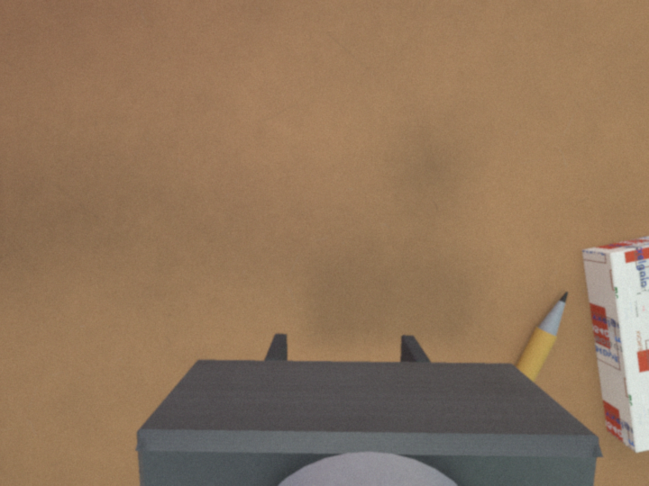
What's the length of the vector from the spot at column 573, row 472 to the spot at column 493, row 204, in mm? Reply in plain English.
roughly 197 mm
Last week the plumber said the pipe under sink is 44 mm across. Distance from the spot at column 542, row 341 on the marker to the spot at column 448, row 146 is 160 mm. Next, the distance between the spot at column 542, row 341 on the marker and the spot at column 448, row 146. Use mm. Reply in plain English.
I get 160 mm.
